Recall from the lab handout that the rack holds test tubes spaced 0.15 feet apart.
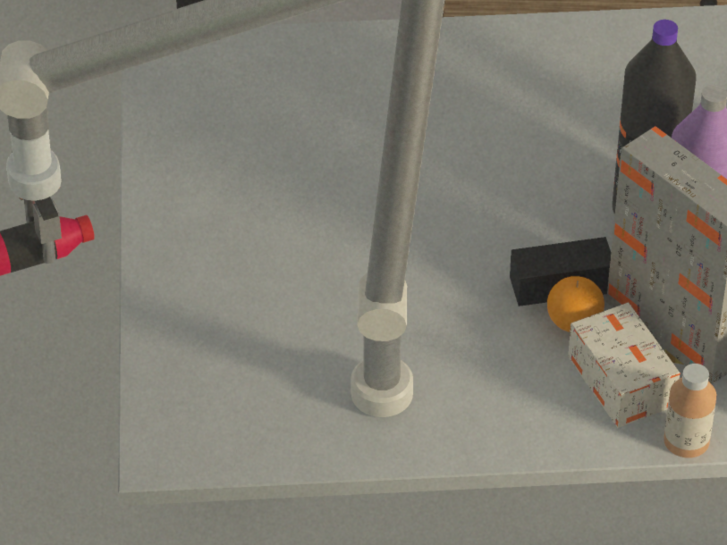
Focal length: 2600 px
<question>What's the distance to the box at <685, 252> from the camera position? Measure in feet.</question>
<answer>10 feet.</answer>
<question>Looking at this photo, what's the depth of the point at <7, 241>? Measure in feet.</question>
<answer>9.6 feet.</answer>
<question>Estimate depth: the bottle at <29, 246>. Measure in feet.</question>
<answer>9.6 feet.</answer>
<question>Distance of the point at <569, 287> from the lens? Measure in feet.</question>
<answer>10.5 feet.</answer>
